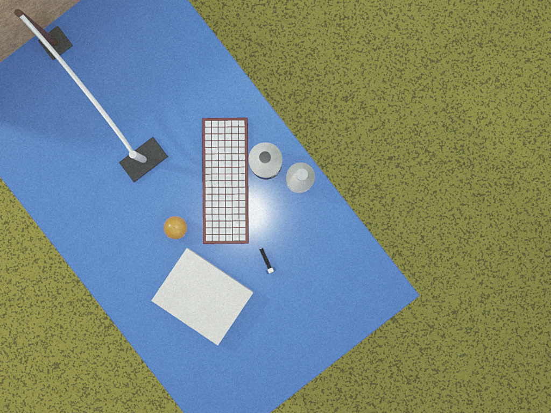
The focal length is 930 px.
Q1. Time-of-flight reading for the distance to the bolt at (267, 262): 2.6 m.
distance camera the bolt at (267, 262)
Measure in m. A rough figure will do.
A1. The depth of the bolt at (267, 262) is 2.6 m.

